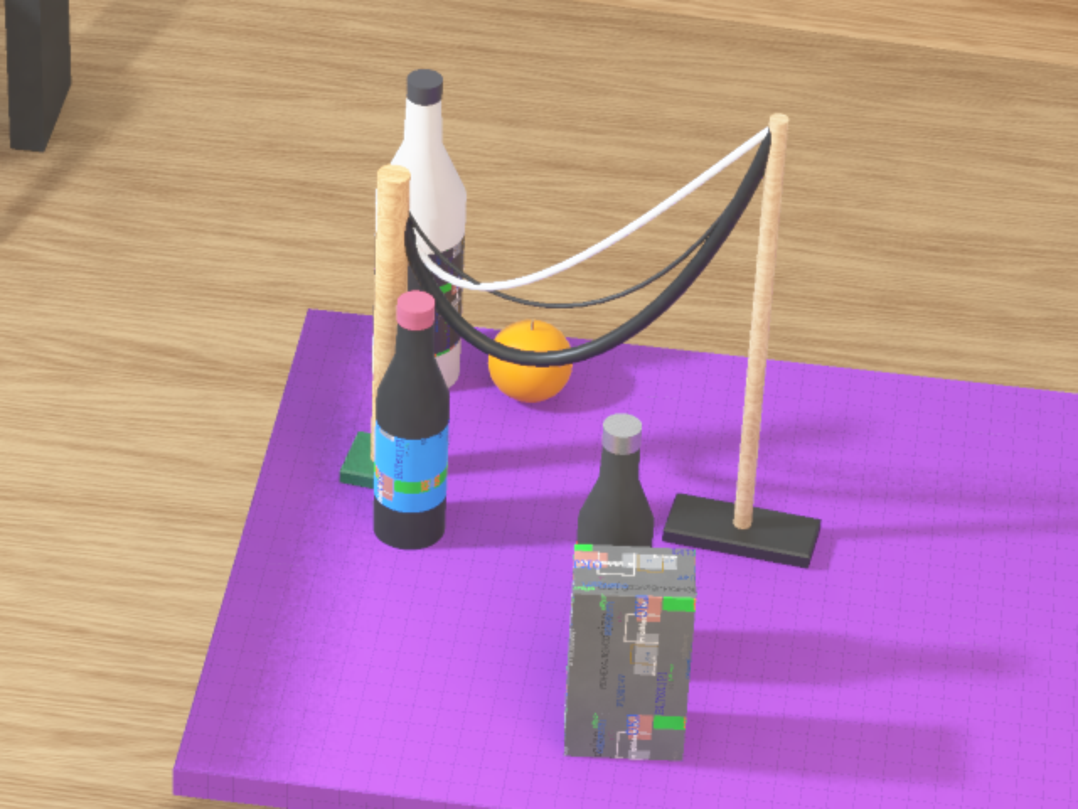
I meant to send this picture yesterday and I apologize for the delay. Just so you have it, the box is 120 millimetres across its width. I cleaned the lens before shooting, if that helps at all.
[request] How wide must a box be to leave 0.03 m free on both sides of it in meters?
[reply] 0.18 m
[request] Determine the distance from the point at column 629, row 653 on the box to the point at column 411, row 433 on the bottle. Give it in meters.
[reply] 0.39 m
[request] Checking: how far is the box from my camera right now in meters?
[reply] 4.23 m
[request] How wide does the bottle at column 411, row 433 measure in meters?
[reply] 0.07 m
